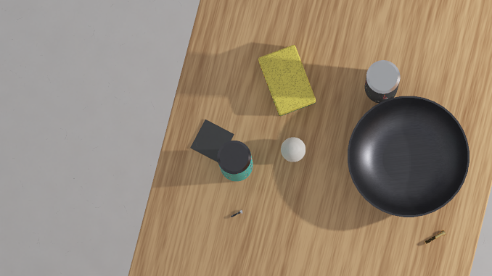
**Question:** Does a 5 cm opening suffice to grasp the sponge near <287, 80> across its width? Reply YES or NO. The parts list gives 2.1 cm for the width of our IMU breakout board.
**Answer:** NO

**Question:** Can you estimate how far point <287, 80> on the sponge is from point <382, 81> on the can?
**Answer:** about 18 cm

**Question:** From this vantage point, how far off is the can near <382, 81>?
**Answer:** about 414 cm

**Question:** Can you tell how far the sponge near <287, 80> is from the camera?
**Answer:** about 425 cm

